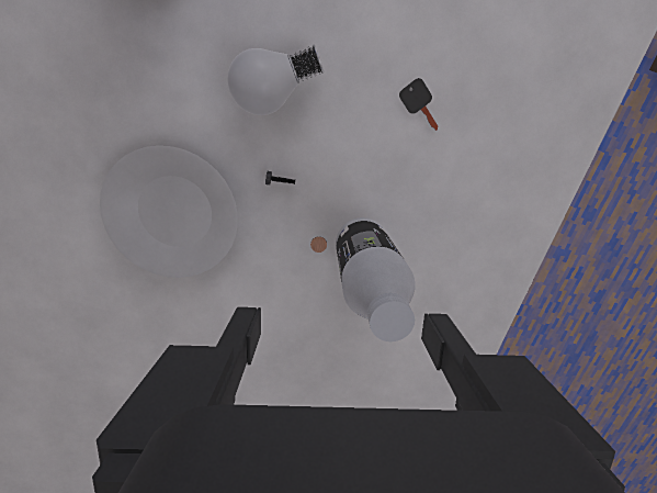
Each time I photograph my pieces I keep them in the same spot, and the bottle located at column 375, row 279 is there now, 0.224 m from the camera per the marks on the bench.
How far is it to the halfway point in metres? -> 0.112 m
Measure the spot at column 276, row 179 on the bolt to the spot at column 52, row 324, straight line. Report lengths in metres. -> 0.286 m
